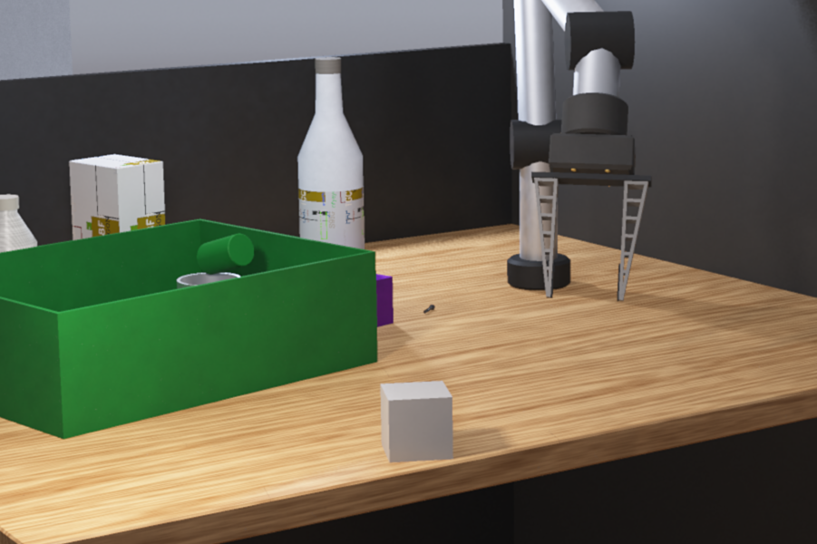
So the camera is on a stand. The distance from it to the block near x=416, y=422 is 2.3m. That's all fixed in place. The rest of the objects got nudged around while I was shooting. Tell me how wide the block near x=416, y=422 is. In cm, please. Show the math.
Depth ≈ 230.0 cm (as stated)
Edge pixels: (380, 423), (451, 420)
Size in the image = sqrt((451 - 380)^2 + (423 - 420)^2) = 71 px
Focal length ≈ 1980 px
Real size = depth * size in the image / focal length = 230.0 * 71 / 1980 = 8.2 cm
